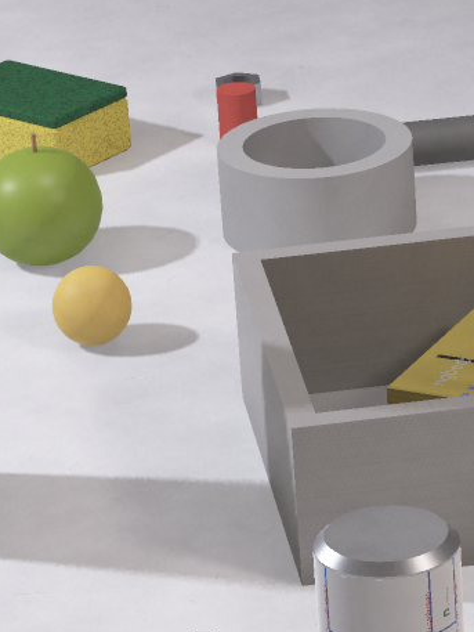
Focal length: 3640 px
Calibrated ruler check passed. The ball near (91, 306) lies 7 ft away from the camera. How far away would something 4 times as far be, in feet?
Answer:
28
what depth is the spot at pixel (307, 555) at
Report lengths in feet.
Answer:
6
